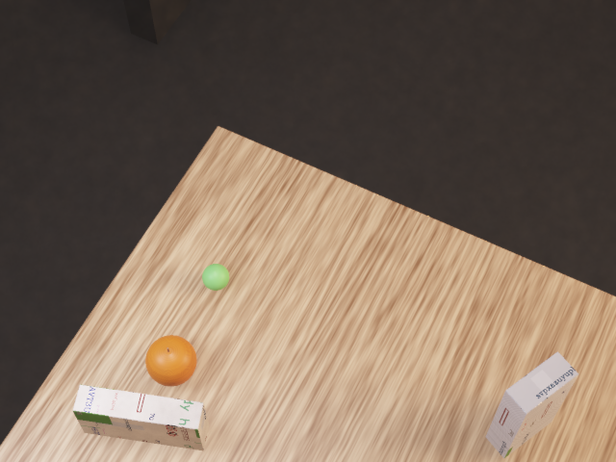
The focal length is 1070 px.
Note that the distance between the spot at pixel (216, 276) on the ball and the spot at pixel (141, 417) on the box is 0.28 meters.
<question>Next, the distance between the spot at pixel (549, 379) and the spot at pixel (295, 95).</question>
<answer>1.85 meters.</answer>
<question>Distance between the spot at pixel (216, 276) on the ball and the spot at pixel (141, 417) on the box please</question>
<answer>0.28 meters.</answer>
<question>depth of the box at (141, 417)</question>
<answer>1.56 meters.</answer>
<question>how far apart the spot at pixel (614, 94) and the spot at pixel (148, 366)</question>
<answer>2.03 meters.</answer>
